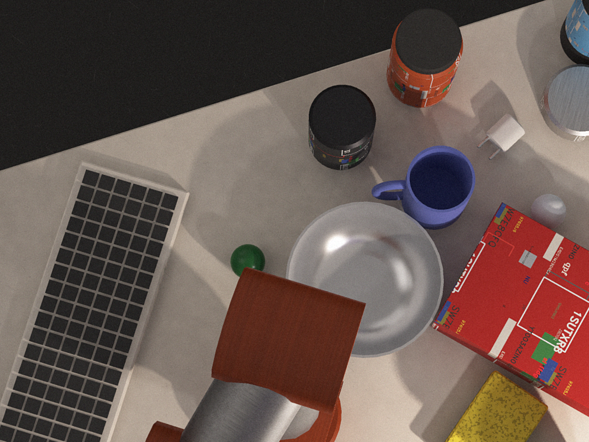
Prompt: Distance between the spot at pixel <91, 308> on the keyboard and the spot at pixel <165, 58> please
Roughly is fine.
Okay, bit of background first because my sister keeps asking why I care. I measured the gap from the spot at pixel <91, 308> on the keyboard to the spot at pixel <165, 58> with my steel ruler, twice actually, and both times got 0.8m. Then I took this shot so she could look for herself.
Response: 0.8m

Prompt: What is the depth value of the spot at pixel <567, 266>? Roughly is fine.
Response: about 1.8m

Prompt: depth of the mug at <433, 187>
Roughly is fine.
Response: about 1.8m

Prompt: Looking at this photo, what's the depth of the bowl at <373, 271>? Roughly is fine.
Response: about 1.8m

